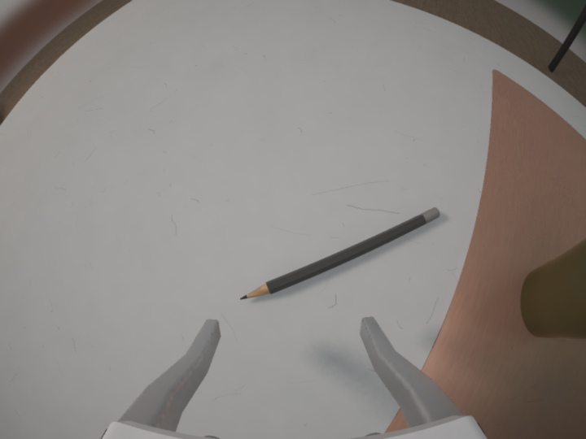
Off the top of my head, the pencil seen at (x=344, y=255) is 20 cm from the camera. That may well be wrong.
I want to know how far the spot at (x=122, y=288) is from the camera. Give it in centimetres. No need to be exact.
16 cm

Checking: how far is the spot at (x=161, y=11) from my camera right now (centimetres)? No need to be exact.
34 cm

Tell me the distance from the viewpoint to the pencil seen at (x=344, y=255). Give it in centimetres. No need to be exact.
16 cm

